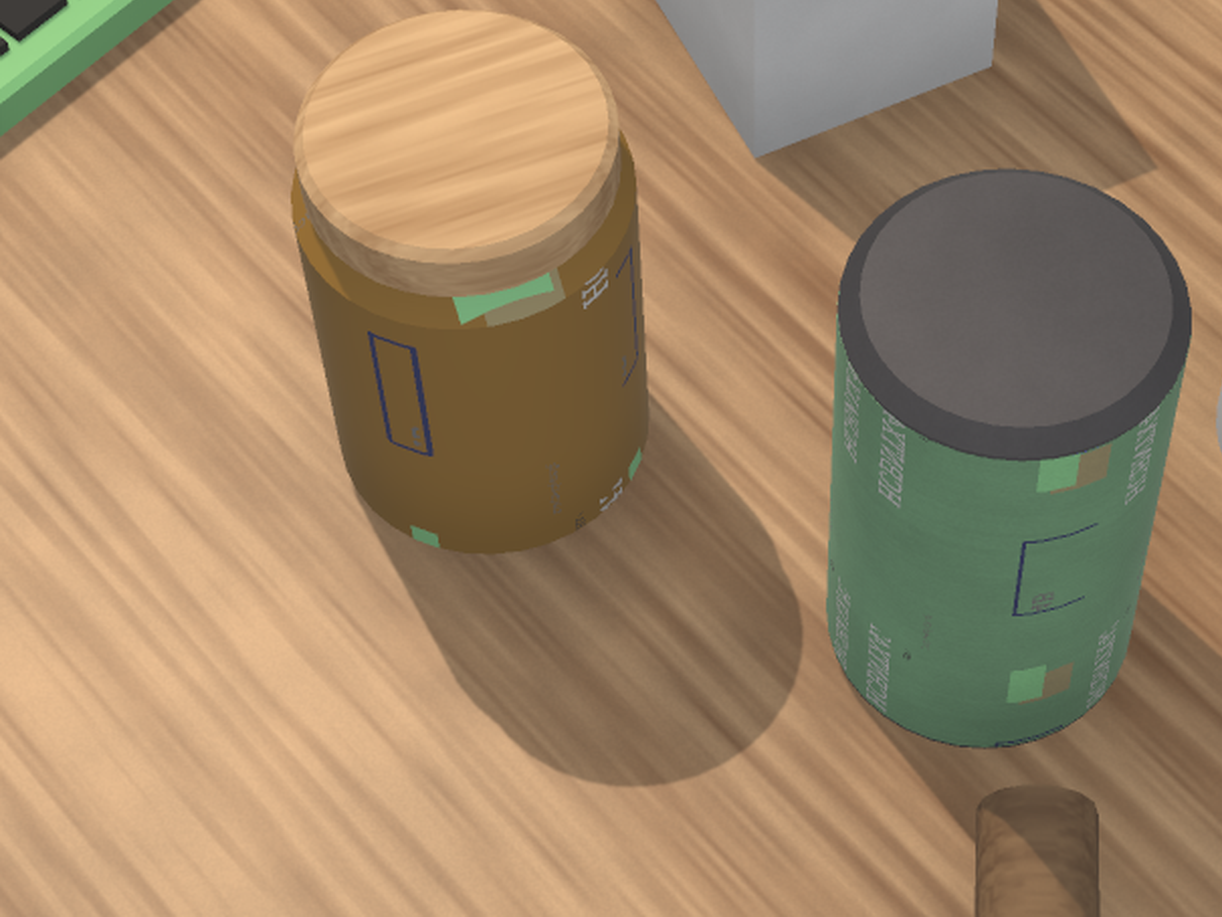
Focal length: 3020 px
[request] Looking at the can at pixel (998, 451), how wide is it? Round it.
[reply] Approx. 6 cm.
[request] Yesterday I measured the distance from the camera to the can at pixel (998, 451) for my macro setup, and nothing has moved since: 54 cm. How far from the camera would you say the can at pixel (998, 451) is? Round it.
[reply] 54 cm.
